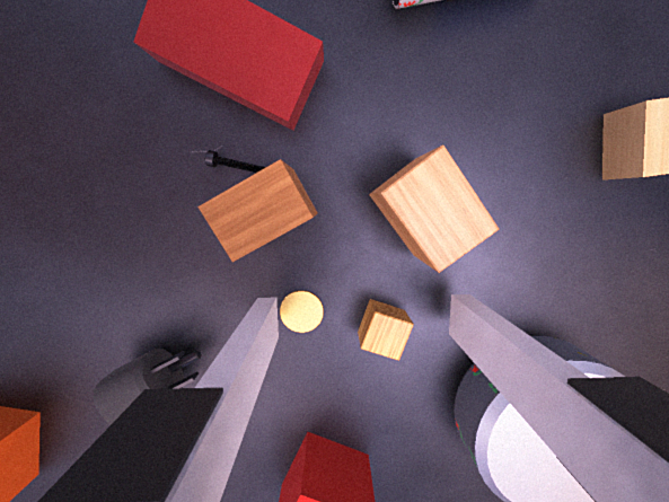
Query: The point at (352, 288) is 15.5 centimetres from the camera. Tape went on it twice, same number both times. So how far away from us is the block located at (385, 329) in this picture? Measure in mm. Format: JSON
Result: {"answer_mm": 139}
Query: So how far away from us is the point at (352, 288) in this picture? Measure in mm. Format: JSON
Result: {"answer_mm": 155}
